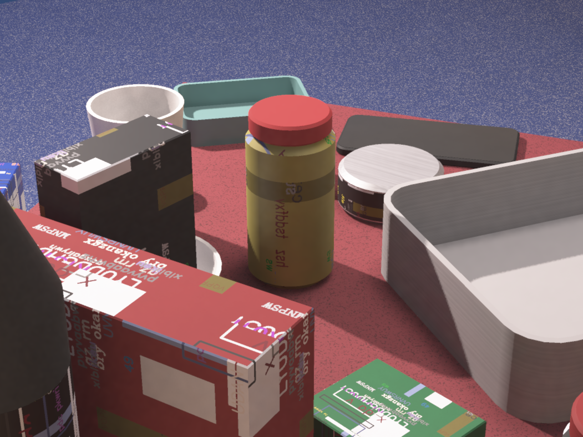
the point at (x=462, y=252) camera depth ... 91.6 cm
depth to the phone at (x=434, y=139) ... 107.9 cm
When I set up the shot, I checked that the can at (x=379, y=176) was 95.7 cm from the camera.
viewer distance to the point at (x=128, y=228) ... 68.6 cm
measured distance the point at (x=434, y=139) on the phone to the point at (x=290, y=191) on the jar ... 28.4 cm
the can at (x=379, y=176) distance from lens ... 95.7 cm
